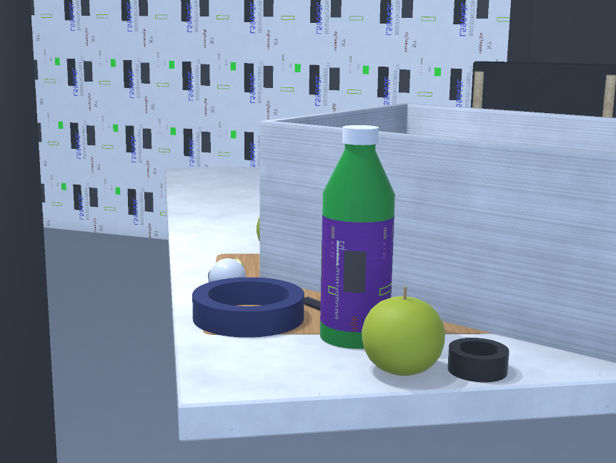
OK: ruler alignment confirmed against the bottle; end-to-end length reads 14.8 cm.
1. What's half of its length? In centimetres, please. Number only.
7.4
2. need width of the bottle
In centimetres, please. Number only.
4.7
